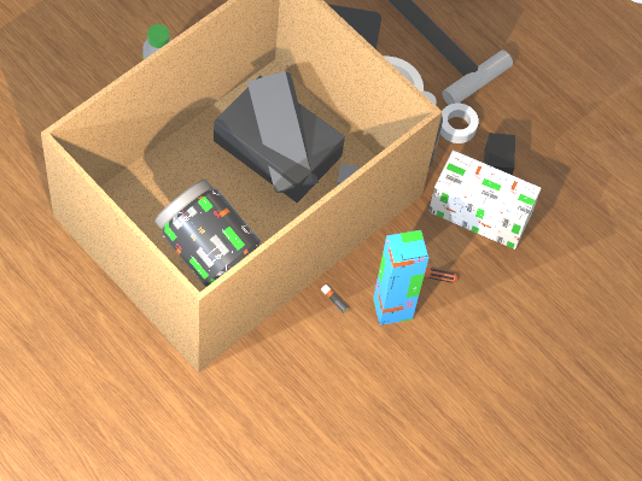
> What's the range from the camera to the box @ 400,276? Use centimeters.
216 cm
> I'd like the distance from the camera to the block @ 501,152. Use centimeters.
236 cm
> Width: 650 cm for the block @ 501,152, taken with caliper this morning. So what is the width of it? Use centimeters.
Roughly 4 cm. The 650 cm figure must have the wrong number or unit.
